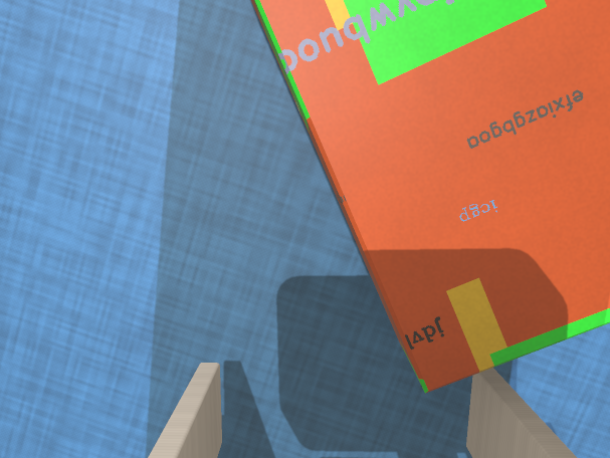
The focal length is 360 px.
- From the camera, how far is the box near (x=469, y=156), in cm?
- ~6.9 cm
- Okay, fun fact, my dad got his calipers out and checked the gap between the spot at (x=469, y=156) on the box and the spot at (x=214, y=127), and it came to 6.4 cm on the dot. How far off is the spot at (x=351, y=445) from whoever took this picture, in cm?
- ~10.6 cm
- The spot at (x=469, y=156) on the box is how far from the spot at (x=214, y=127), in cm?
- 6.4 cm
